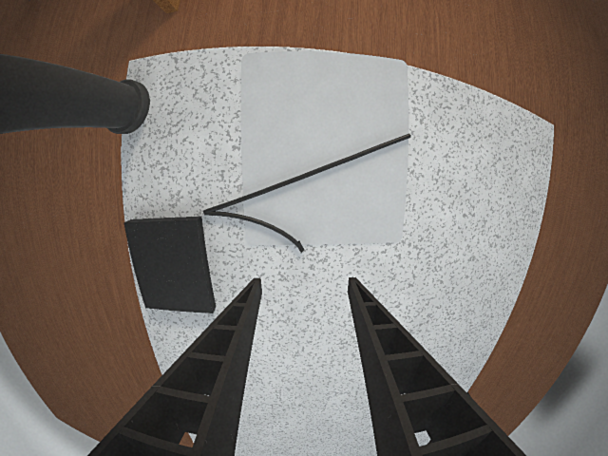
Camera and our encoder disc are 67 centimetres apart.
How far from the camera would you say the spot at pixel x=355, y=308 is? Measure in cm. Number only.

9.9

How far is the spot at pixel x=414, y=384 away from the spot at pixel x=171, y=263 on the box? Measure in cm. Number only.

39.5

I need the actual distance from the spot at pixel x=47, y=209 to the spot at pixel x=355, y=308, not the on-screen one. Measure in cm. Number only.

221.8

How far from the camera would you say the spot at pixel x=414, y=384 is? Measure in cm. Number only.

6.5

